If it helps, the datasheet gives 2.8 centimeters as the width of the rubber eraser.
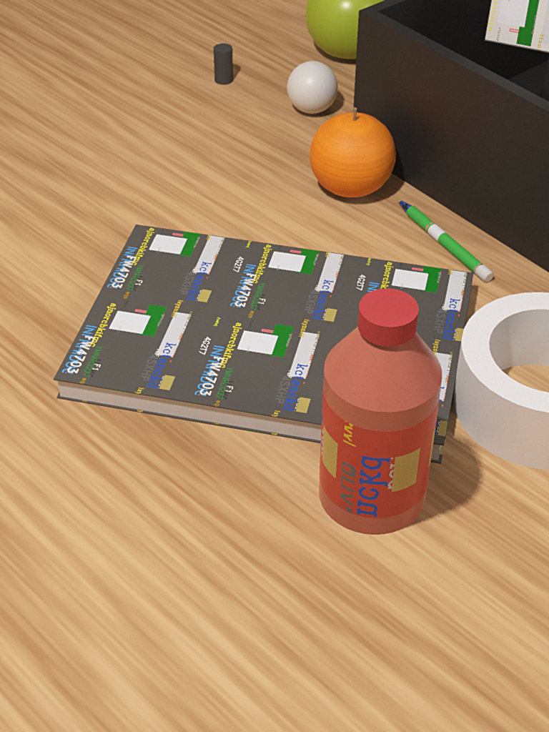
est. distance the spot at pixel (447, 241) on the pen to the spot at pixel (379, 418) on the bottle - 28.7 centimeters.
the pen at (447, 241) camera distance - 85.5 centimeters.
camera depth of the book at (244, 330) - 77 centimeters.
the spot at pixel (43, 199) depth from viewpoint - 90.7 centimeters.
